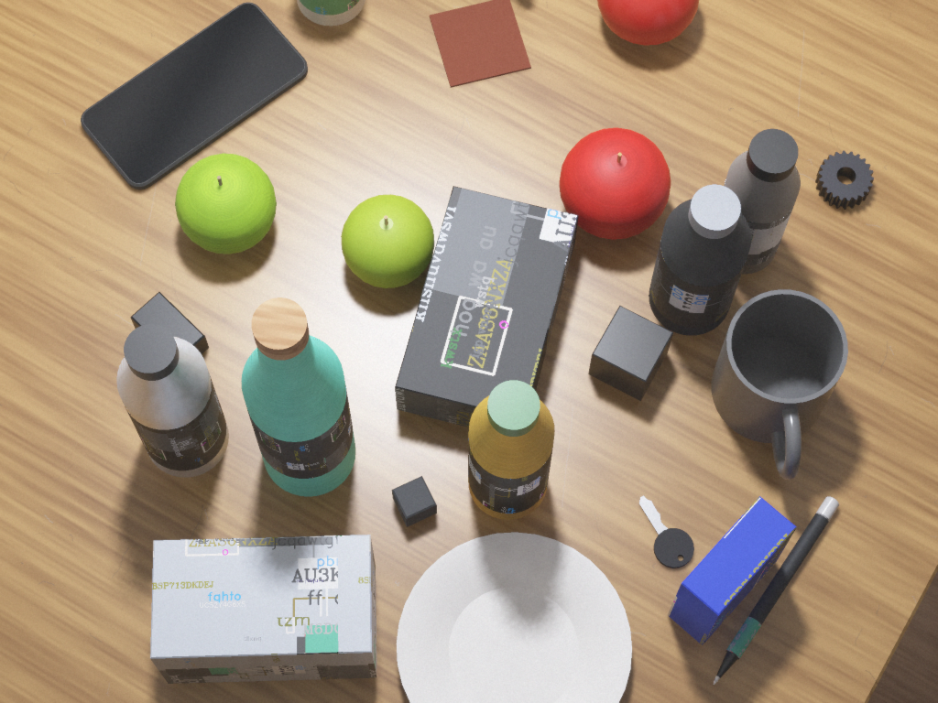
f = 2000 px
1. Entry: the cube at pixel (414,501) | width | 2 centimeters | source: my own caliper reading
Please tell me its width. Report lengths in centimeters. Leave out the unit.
2
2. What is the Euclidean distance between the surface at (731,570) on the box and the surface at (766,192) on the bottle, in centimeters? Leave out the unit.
21
